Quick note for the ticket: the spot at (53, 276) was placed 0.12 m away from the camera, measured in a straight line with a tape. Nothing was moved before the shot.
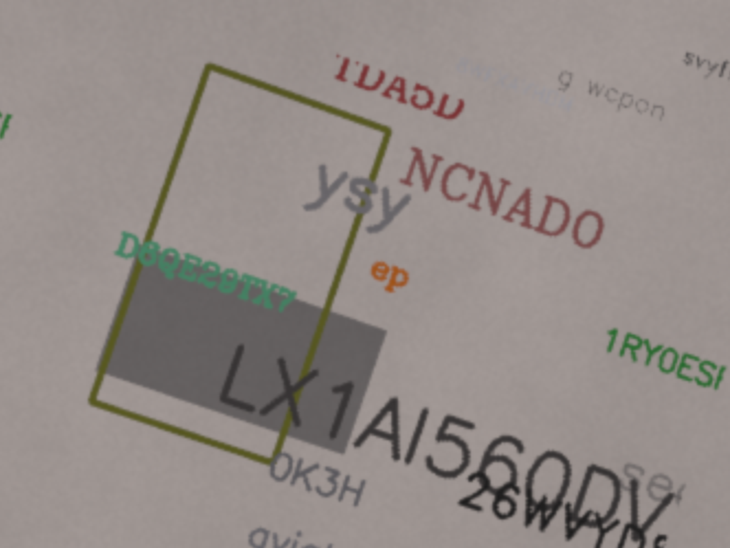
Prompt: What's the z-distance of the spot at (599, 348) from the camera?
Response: Relative to the camera, the spot at (599, 348) sits at a depth of 0.124 m.

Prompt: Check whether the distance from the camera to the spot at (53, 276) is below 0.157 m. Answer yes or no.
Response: Yes

